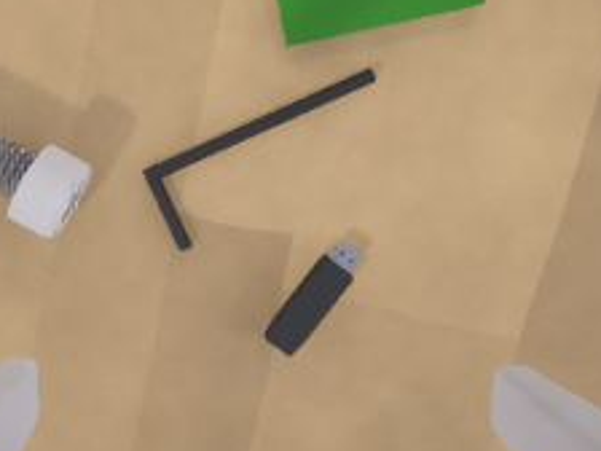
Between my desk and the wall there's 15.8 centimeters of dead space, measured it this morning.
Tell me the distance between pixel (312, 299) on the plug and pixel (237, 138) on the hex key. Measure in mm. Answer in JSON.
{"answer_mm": 54}
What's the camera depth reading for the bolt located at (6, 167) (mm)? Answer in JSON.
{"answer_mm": 178}
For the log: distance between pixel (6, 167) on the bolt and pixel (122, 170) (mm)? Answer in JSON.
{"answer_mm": 35}
